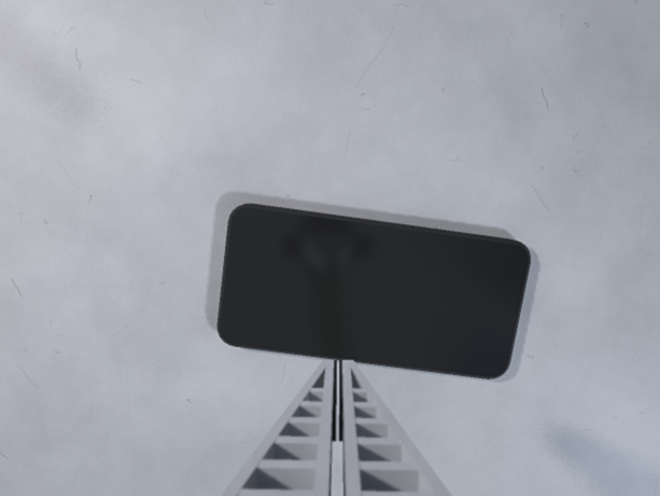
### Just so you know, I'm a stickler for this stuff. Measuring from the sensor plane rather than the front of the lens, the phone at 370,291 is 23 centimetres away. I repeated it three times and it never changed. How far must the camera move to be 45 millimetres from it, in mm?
185 millimetres.

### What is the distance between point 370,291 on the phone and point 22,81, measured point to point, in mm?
About 206 millimetres.

